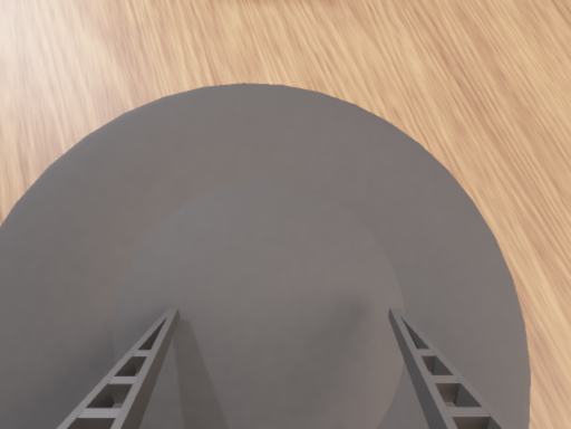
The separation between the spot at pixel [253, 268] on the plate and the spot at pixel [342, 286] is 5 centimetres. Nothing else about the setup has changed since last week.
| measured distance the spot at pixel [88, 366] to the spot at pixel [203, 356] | 5 centimetres |
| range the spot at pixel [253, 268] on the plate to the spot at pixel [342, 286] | 5 centimetres |
